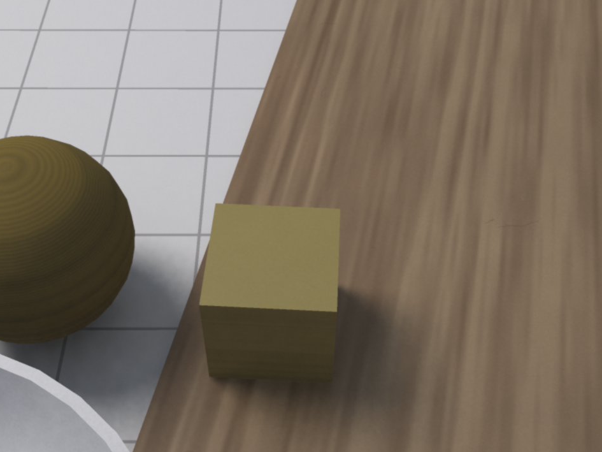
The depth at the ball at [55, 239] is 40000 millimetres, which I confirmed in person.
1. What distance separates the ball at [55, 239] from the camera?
It looks closer to 211 millimetres, so I'd double-check that 40000 millimetres.
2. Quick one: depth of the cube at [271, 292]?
215 millimetres
